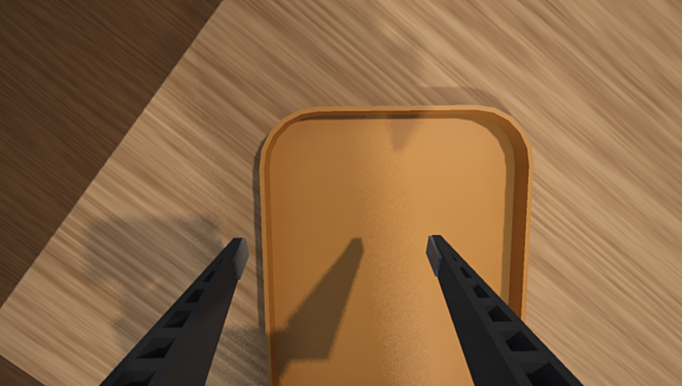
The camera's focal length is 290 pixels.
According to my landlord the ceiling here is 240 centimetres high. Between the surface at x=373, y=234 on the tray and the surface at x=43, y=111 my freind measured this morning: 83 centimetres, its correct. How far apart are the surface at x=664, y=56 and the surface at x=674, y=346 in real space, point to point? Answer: 17.2 centimetres
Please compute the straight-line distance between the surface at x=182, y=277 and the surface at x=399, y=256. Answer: 12.7 centimetres
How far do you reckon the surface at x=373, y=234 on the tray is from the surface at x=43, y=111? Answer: 83 centimetres
